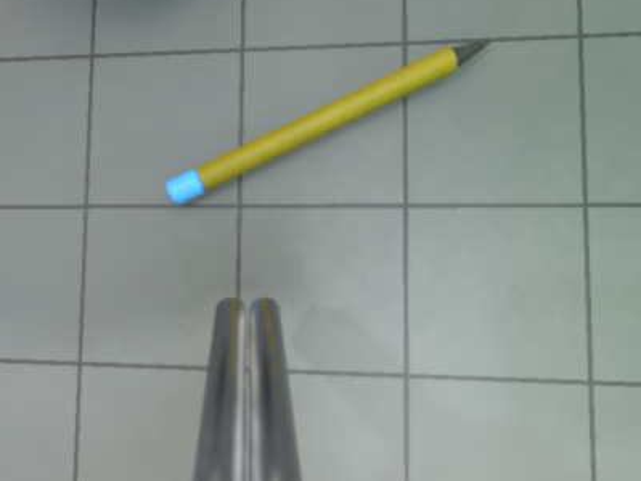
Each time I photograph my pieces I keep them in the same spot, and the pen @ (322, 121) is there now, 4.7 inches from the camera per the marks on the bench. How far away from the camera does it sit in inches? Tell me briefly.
4.7 inches.
